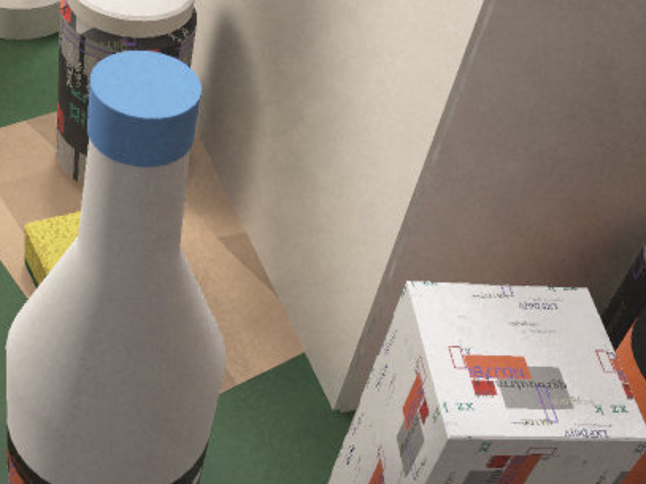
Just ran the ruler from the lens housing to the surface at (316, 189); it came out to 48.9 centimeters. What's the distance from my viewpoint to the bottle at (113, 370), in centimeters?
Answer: 27.5 cm.
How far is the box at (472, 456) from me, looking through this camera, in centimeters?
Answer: 30.1 cm.
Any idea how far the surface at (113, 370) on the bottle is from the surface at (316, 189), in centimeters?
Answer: 22.9 cm.
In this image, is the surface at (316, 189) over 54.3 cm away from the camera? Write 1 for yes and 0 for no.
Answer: 0
